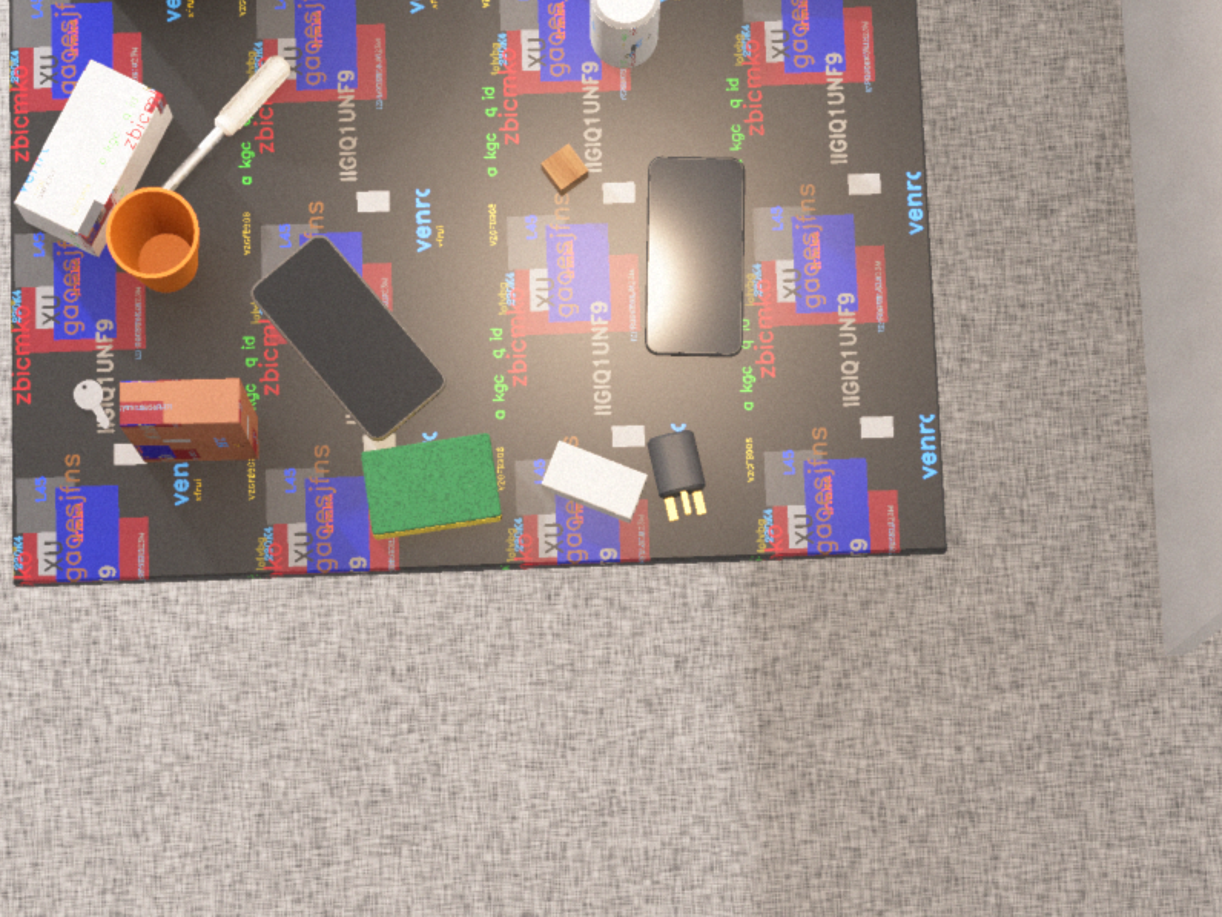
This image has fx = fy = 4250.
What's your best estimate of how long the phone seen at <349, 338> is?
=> ~0.16 meters.
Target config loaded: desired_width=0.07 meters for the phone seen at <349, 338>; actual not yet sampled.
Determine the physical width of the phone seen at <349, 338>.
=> ~0.08 meters.
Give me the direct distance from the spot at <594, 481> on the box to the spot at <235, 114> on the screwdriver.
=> ~0.4 meters.
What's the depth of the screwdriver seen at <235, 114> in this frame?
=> ~3.32 meters.
